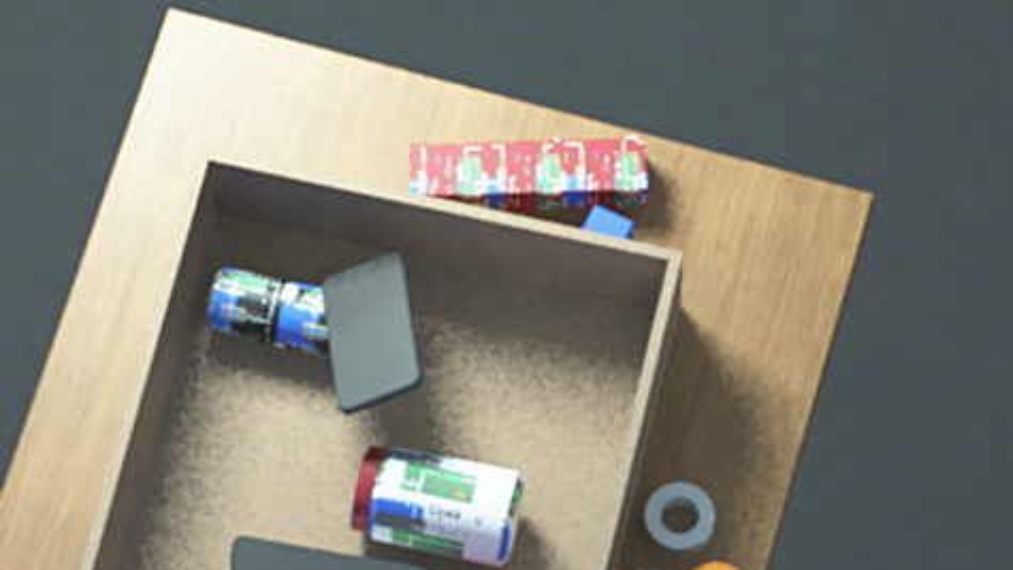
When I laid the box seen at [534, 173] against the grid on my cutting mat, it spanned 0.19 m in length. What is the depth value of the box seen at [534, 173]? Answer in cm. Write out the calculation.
Real span ≈ 19.0 cm (from the question)
Edge pixels: (410, 179), (644, 172)
Span in the image = √((644 − 410)² + (179 − 172)²) = 234 px
Focal length ≈ 5350 px
Distance = focal length × real span ÷ span in the image = 5350 × 19.0 ÷ 234 = 434.4 cm
